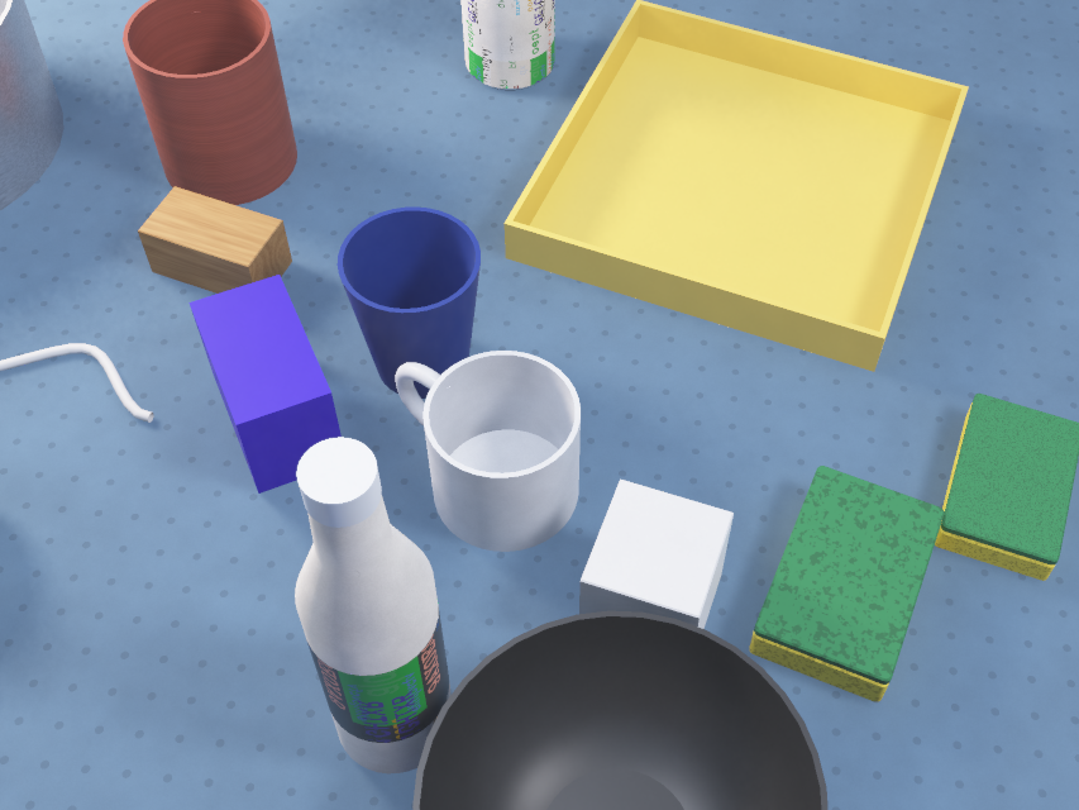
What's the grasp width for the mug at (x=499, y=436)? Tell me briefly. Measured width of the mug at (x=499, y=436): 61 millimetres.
61 millimetres
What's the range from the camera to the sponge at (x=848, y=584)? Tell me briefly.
The depth is 546 millimetres.
